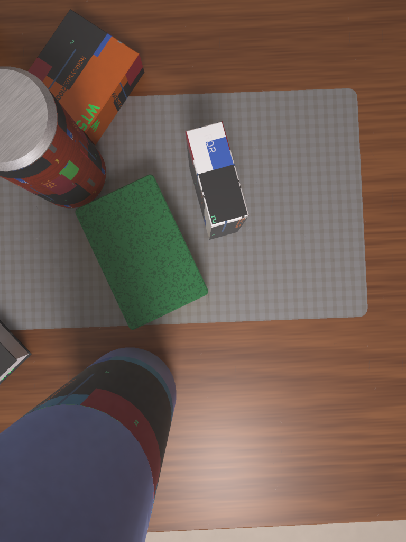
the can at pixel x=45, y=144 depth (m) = 0.22
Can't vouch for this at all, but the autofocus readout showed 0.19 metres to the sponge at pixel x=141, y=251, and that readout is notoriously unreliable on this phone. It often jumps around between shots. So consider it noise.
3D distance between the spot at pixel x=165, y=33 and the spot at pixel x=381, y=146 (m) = 0.23
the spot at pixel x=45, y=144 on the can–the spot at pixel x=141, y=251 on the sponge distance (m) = 0.11
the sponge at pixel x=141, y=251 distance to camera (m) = 0.3
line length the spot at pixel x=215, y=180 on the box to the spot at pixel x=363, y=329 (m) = 0.2
